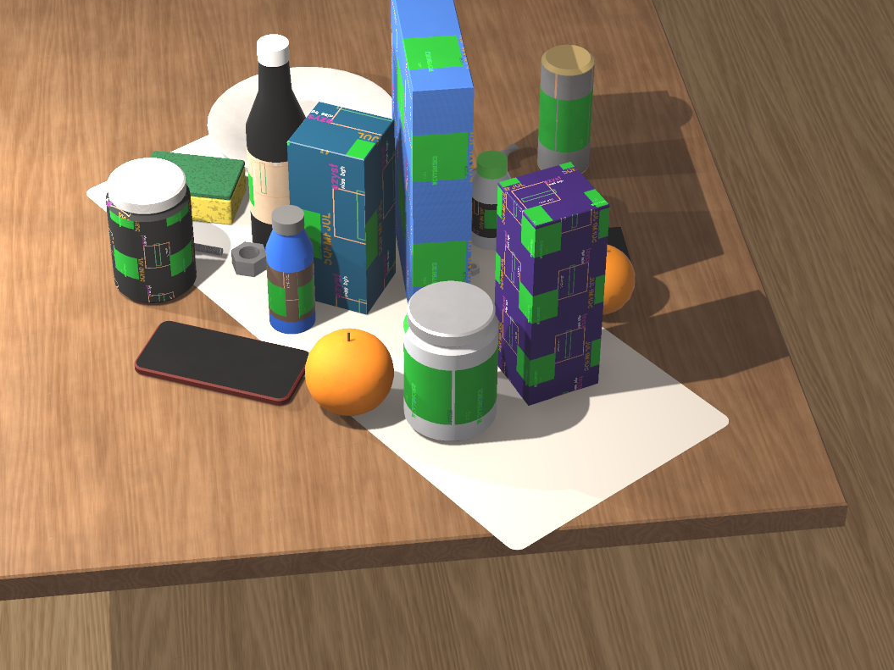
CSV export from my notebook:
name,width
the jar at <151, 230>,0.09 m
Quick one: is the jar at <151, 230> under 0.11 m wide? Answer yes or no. Yes.
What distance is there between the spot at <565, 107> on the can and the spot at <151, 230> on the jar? I get 0.51 m.
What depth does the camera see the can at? That's 2.63 m.
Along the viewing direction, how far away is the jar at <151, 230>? The depth is 2.46 m.
